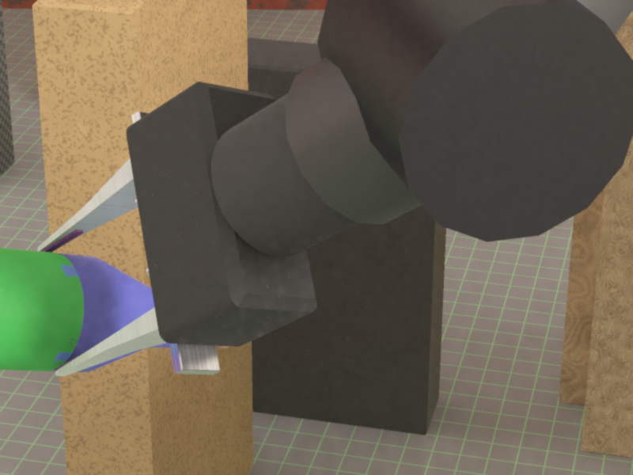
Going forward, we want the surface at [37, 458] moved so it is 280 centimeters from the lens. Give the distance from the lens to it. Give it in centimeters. 237.9
